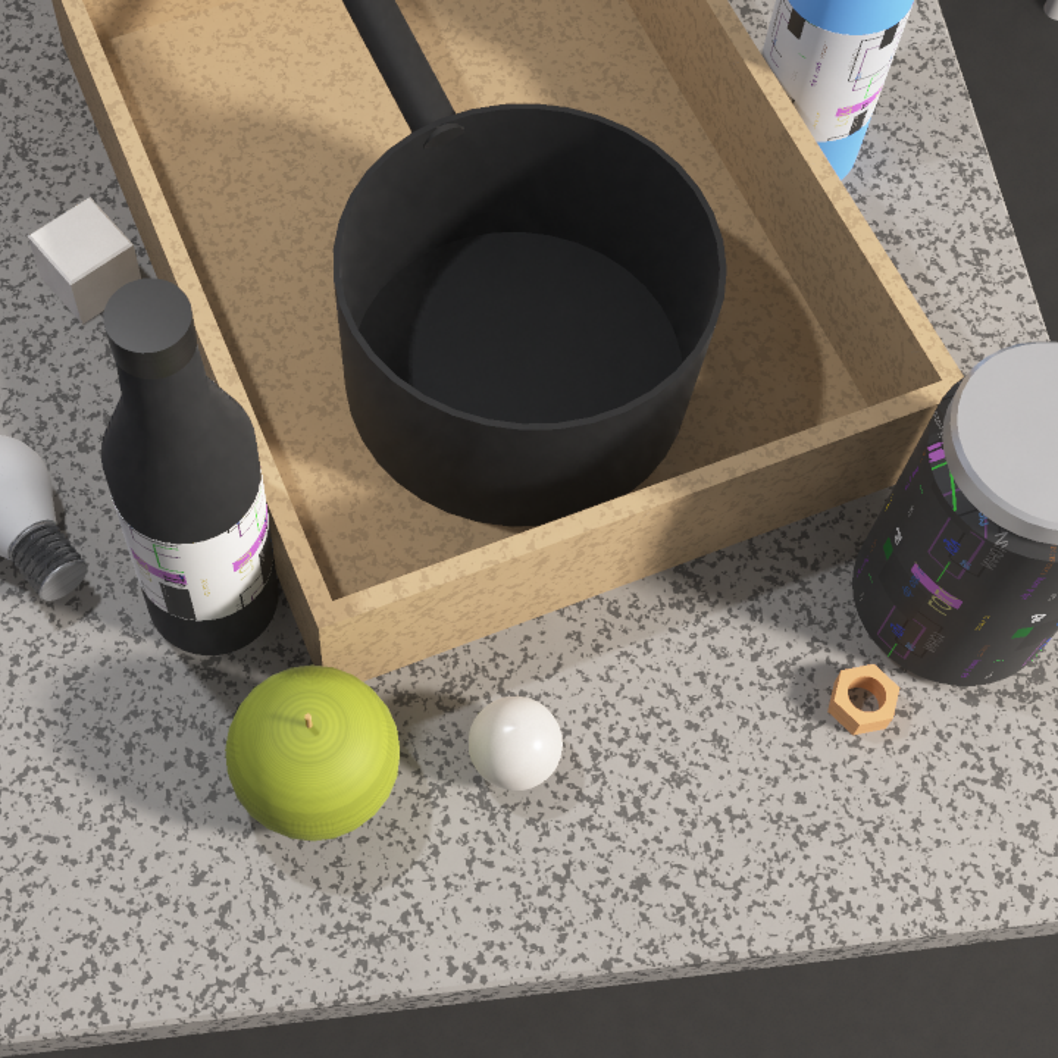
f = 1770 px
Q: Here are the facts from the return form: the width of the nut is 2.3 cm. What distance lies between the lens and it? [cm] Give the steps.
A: Real size = 2.3 cm, as given
Edge pixels: (833, 693), (894, 706)
Size in the image = √((894 − 833)² + (706 − 693)²) = 62 px
Depth = focal length × real size / size in the image = 1770 × 2.3 / 62 = 65.7 cm
